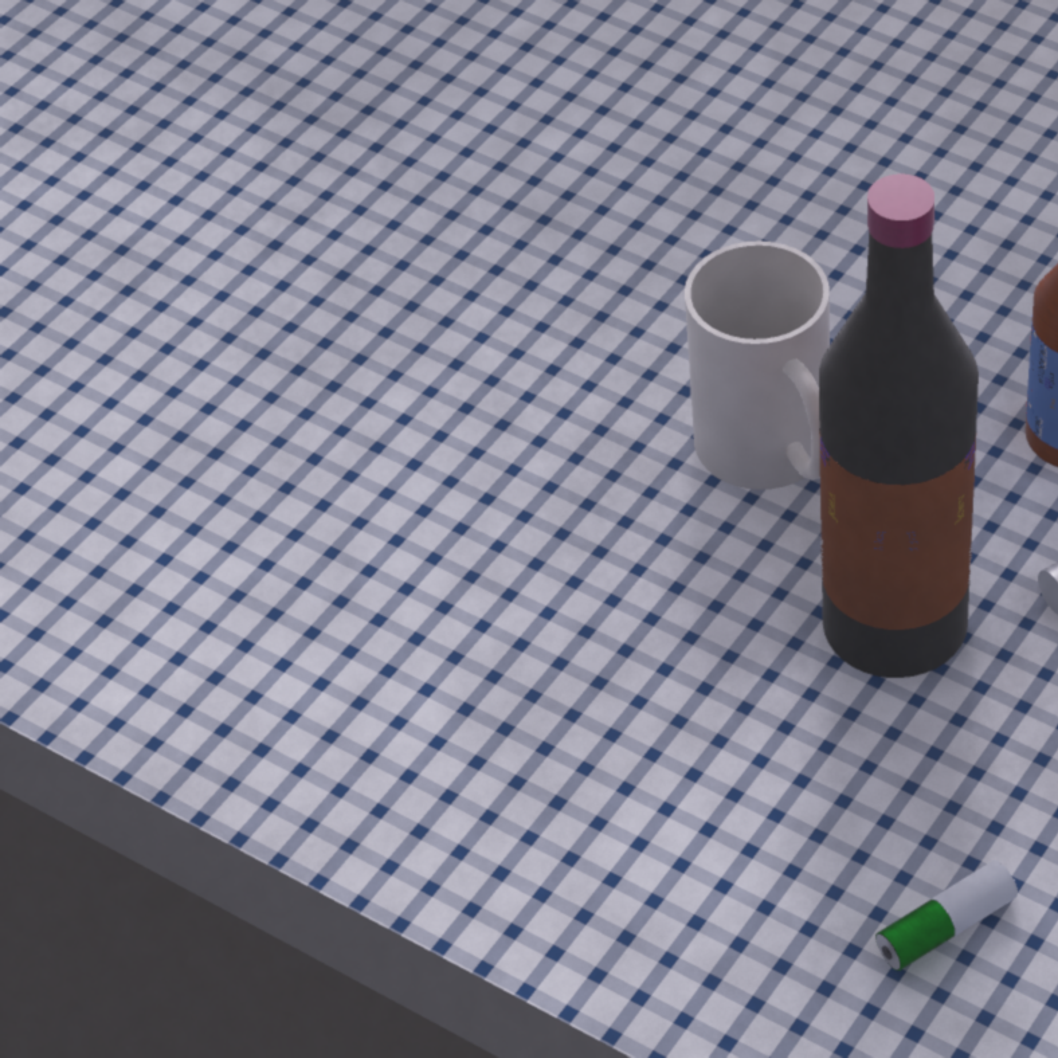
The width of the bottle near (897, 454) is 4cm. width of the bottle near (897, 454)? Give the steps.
True size = 4.0 cm, as given
Answer: 4.0 cm
